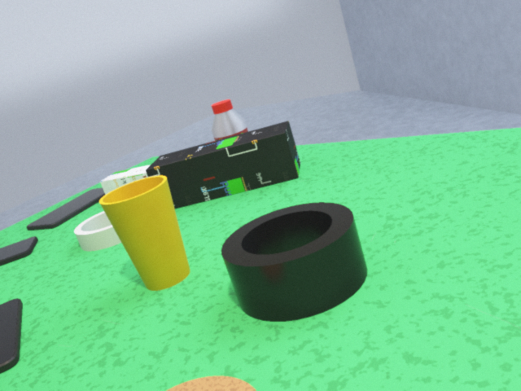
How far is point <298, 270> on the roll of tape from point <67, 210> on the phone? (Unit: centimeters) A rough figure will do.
63 centimeters

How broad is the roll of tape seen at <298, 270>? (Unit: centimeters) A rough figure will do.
10 centimeters

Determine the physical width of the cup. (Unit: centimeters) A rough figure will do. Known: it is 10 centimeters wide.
10 centimeters

